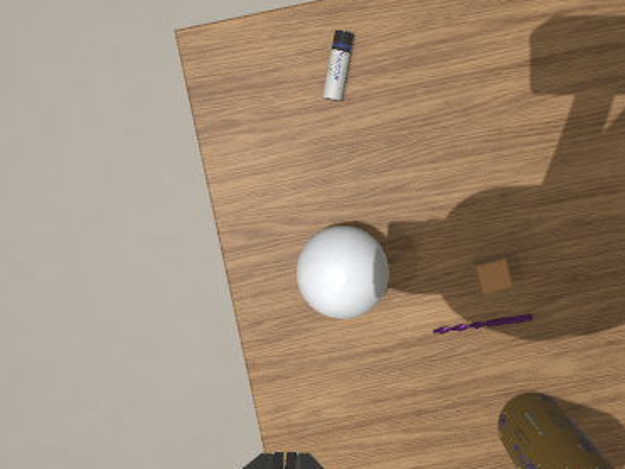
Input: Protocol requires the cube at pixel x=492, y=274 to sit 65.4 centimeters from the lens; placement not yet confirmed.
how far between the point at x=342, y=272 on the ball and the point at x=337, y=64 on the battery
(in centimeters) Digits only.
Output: 15.3
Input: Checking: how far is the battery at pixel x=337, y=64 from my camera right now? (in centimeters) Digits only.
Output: 48.5
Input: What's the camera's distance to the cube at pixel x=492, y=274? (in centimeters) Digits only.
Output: 49.1
